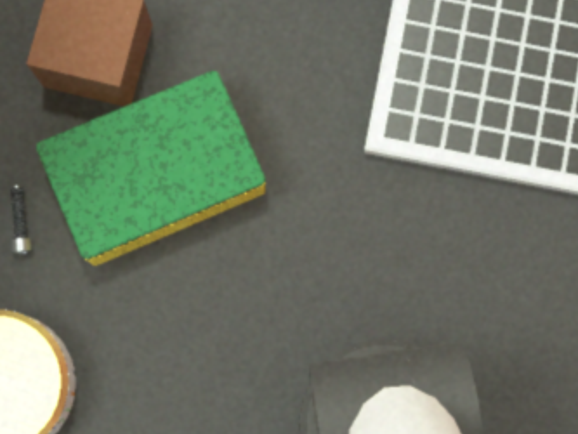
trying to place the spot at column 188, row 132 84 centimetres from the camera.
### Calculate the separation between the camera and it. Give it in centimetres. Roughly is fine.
79 centimetres

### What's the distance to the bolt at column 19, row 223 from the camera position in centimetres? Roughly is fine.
82 centimetres

